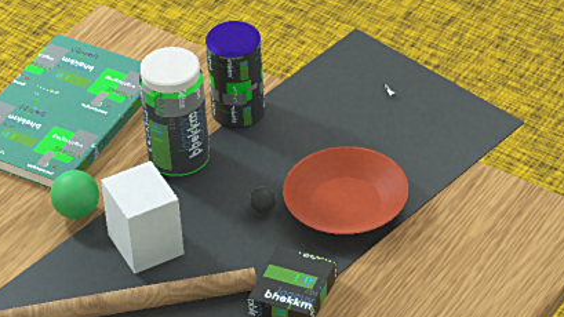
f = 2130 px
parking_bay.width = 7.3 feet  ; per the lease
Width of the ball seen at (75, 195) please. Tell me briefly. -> Something like 0.2 feet.
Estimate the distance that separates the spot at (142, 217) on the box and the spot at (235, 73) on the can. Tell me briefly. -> Looks like 0.8 feet.
